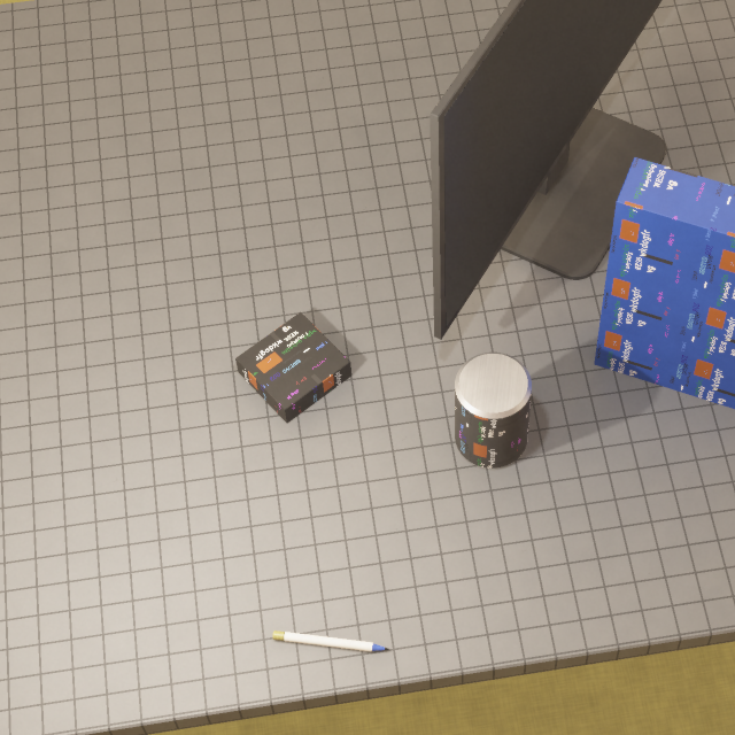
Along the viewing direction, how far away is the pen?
Maybe 1.59 m.

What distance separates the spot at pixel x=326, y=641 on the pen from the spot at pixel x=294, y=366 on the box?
I get 0.29 m.

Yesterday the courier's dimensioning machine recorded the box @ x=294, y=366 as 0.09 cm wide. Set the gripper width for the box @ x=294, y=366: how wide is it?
0.09 cm can't be right. It looks like about 0.09 m.

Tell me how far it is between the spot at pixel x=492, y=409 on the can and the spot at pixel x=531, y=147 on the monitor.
The distance is about 0.27 m.

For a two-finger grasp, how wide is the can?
0.07 m, roughly.

